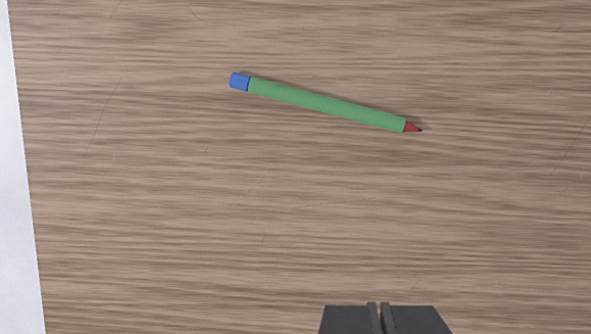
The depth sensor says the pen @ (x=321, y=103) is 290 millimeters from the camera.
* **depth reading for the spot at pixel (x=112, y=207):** 321 millimeters
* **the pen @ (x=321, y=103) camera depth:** 290 millimeters
